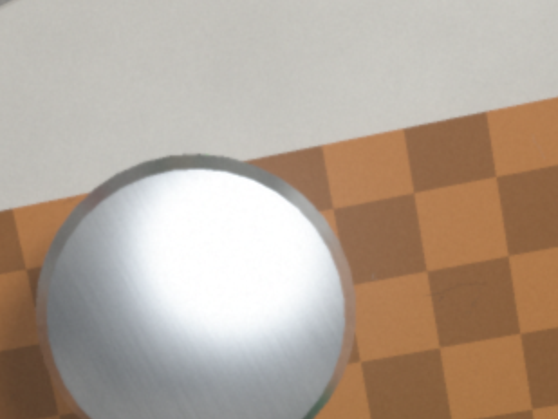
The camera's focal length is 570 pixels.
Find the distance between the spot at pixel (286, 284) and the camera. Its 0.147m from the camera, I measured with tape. 0.147m.
